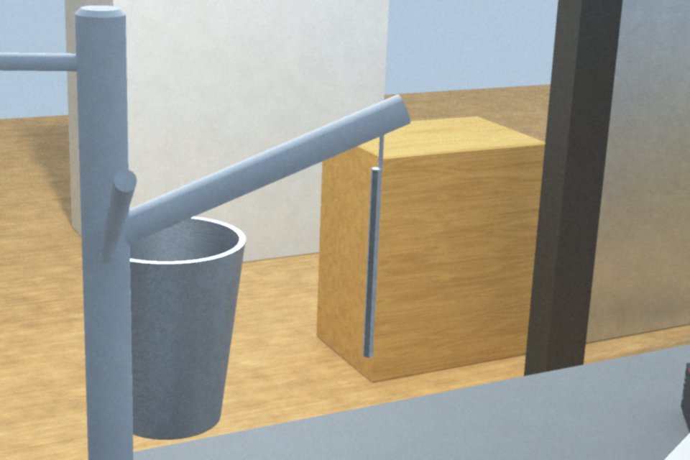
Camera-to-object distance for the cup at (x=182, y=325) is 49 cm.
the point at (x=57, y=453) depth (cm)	197
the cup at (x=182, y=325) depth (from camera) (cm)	49
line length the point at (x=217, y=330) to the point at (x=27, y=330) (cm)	205
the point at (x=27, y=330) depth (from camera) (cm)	245
